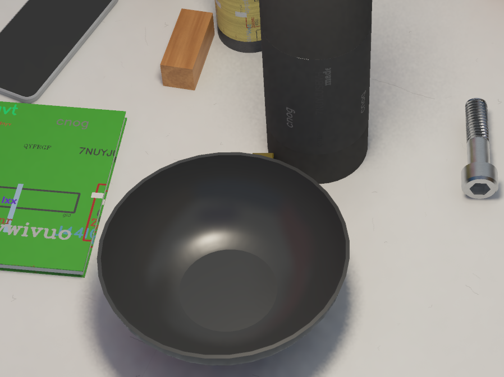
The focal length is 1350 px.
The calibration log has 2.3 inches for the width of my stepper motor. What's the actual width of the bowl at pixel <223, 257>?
~7.6 inches
